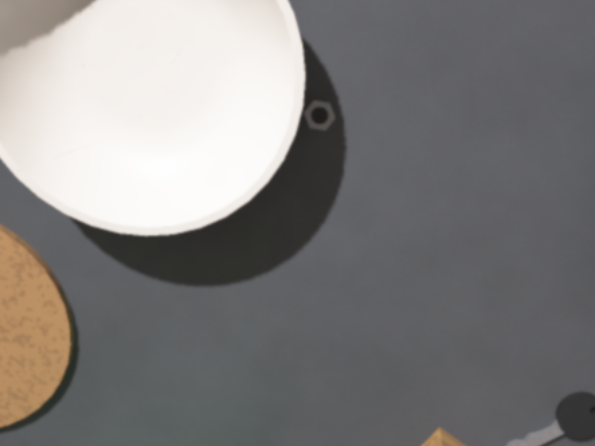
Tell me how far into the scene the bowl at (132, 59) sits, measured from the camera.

about 272 millimeters

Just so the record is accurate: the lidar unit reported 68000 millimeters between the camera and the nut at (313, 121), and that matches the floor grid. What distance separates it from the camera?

It looks closer to 272 millimeters, so I'd double-check that 68000 millimeters.

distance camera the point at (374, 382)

about 307 millimeters

